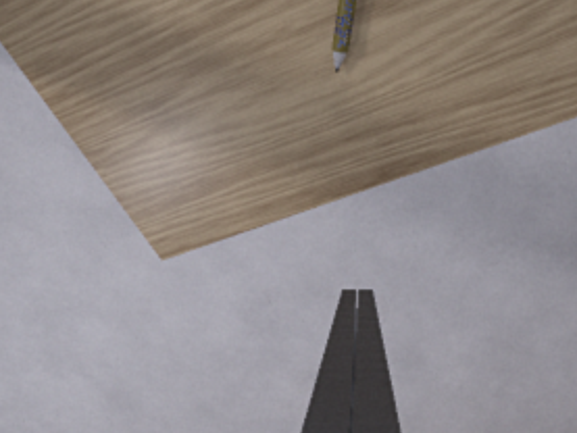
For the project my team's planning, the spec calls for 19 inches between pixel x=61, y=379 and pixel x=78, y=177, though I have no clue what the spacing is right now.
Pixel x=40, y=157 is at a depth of 16 inches.
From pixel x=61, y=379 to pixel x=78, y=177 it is 10 inches.
